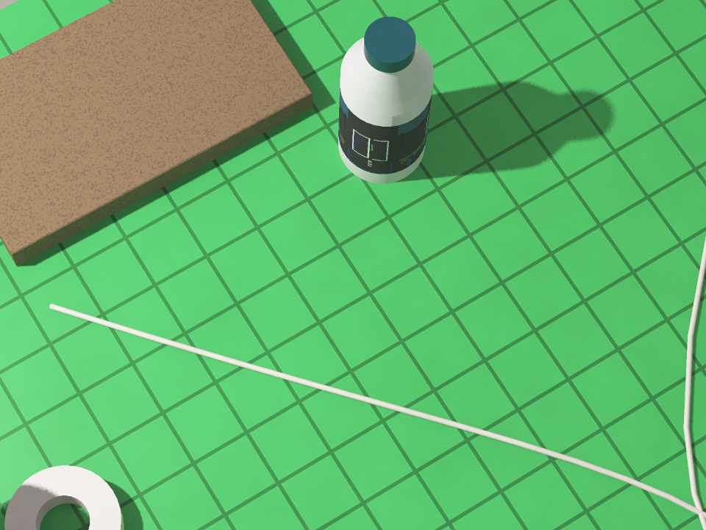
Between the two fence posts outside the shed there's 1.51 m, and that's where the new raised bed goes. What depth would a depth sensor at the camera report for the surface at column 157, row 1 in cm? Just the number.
128.5

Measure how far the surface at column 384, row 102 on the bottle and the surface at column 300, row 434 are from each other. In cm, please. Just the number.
20.9

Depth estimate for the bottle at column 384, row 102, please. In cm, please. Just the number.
116.5

